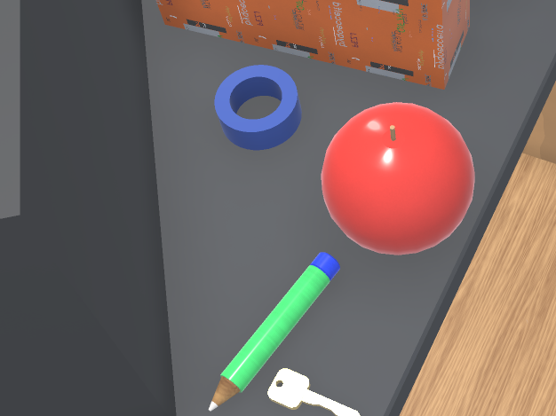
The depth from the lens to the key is 53.5 cm.
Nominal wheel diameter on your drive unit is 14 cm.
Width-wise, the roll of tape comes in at 4.9 cm.
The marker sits 54.4 cm from the camera.
